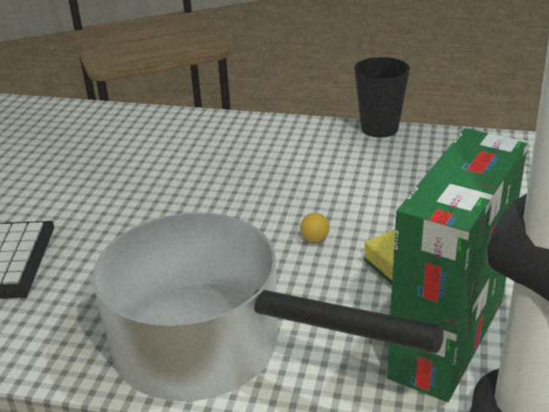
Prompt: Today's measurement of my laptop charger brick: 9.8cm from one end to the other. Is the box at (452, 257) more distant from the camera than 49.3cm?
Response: yes

